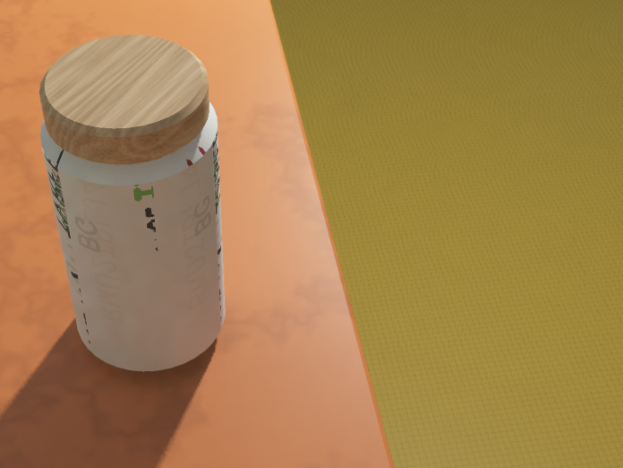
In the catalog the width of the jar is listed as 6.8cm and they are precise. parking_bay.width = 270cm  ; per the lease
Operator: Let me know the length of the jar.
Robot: 15.2cm.
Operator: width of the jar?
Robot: 6.8cm wide.
